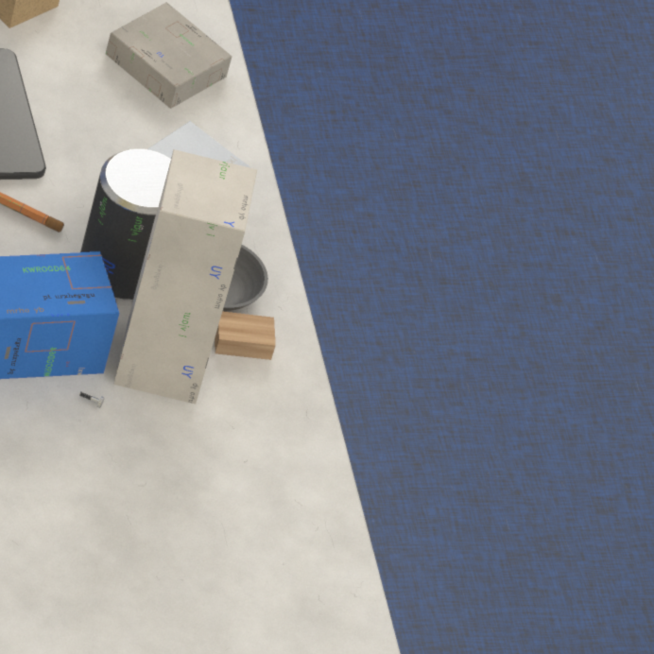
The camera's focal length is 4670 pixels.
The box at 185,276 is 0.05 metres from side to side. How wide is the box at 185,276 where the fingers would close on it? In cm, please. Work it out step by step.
True size ≈ 5.0 cm (as stated)
There's nothing to calculate: the width is 5.0 cm.
